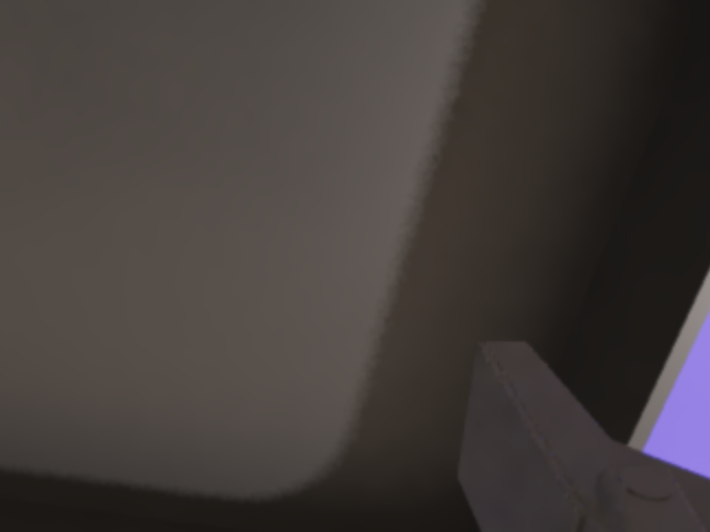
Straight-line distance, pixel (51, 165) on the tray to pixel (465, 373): 3.9 inches.
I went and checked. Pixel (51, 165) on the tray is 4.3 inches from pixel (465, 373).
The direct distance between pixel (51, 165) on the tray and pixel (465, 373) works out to 4.3 inches.
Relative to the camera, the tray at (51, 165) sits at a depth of 7.3 inches.
